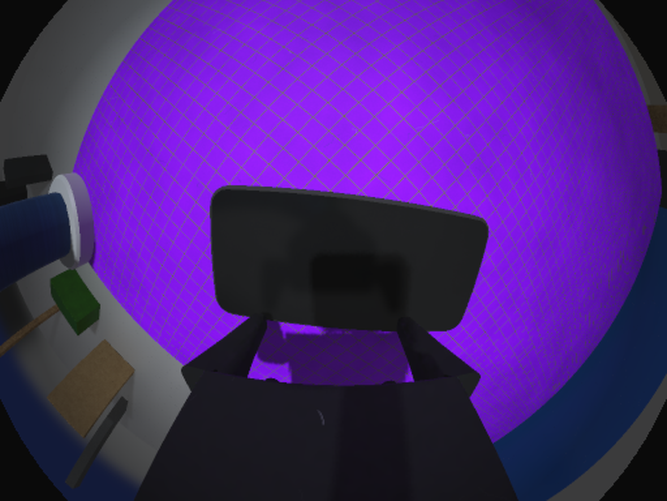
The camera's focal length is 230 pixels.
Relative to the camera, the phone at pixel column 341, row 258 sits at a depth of 4.5 inches.
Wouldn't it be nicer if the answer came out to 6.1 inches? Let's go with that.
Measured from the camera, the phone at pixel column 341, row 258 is 4.5 inches away.
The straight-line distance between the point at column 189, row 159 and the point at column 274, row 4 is 4.4 inches.
